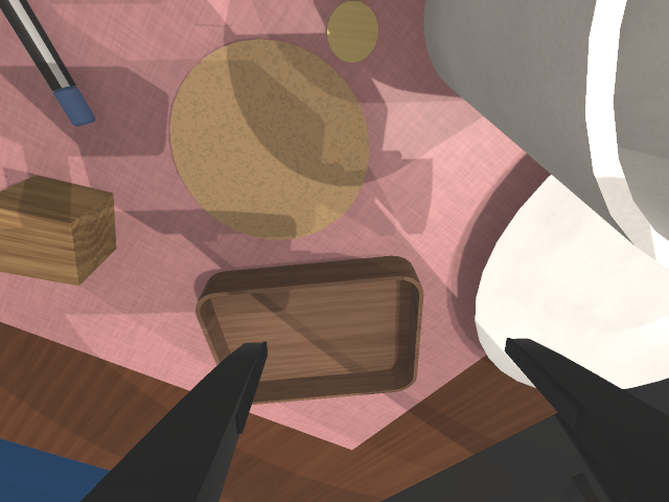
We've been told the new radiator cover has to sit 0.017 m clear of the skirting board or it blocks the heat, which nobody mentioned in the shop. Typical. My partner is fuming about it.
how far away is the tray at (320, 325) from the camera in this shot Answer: 0.201 m
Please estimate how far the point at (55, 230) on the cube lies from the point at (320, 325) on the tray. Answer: 0.135 m
